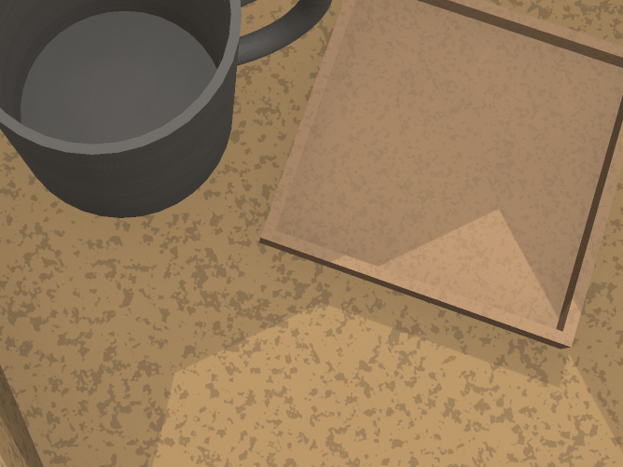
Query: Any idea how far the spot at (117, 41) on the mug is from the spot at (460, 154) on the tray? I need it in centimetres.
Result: I'd say 13.6 centimeters.
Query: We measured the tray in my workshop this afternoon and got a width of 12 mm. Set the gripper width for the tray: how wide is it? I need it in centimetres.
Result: Roughly 11.5 centimeters. The 12 mm figure must have the wrong number or unit.
